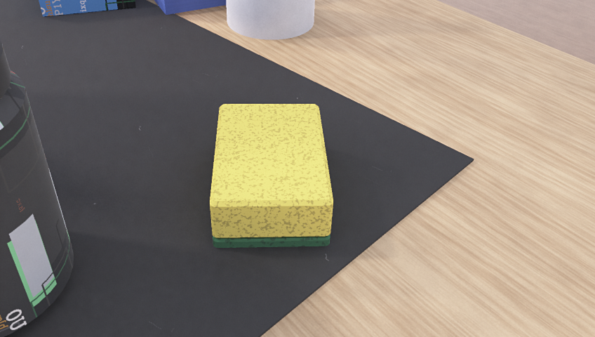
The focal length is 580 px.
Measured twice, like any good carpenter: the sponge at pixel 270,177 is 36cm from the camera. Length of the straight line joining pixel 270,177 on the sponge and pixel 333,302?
Straight-line distance, pixel 270,177 on the sponge to pixel 333,302: 8.5cm.
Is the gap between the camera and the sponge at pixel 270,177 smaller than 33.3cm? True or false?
false
